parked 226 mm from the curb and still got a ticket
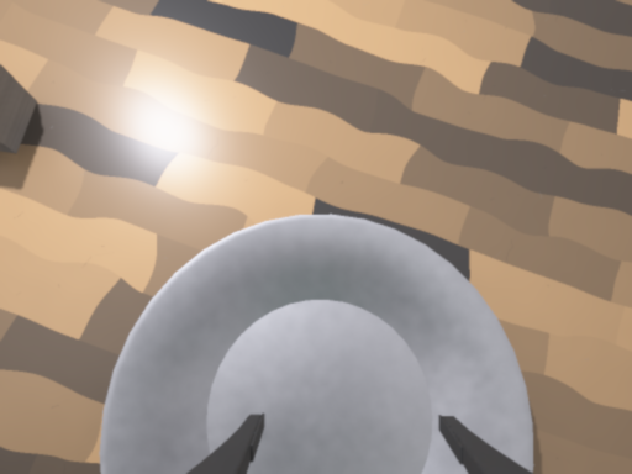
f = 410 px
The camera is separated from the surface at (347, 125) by 247 mm.
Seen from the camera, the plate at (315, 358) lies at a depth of 204 mm.
